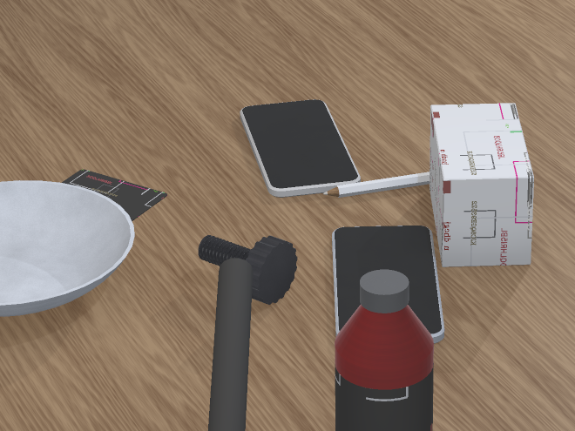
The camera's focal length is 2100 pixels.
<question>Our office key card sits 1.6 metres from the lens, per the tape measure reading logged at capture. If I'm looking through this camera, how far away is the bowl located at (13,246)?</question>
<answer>1.6 metres</answer>
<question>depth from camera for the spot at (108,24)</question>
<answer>1.97 metres</answer>
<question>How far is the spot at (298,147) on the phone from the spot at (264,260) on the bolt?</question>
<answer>0.24 metres</answer>
